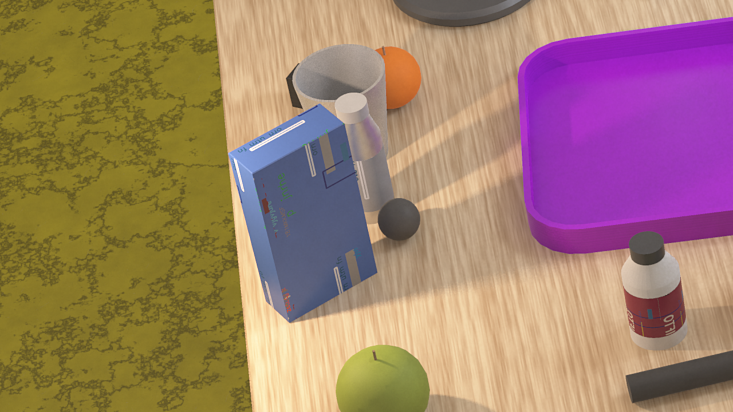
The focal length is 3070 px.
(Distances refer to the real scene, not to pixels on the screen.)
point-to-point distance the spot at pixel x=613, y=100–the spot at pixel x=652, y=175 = 0.12 m.
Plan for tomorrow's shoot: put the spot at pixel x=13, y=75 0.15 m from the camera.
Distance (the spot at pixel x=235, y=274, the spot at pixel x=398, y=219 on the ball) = 1.18 m.
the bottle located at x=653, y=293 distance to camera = 2.64 m.
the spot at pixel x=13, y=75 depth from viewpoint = 4.41 m.
